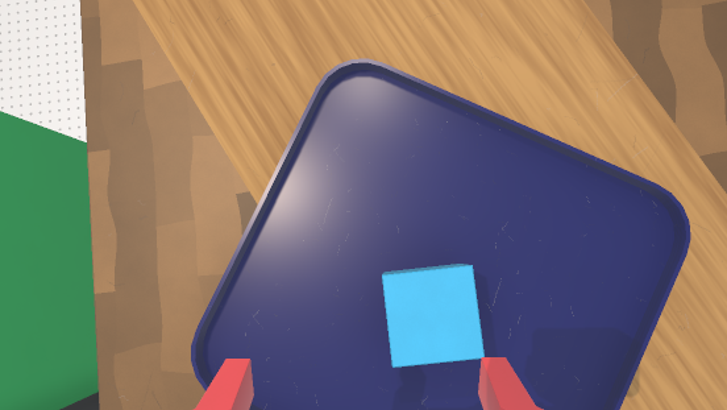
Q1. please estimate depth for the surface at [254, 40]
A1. The camera sees the surface at [254, 40] at a depth of 32.1 cm.

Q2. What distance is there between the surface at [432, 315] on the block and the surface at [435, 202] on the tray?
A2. The Euclidean distance from the surface at [432, 315] on the block to the surface at [435, 202] on the tray measures 8.2 cm.

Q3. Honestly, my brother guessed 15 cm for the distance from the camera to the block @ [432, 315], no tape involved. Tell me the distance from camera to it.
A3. The block @ [432, 315] is at a depth of 24.3 cm.

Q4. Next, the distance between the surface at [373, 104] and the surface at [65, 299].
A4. The 3D distance between the surface at [373, 104] and the surface at [65, 299] comes to 61.8 cm.

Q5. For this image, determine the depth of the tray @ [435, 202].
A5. The tray @ [435, 202] has a depth from the camera of 29.8 cm.

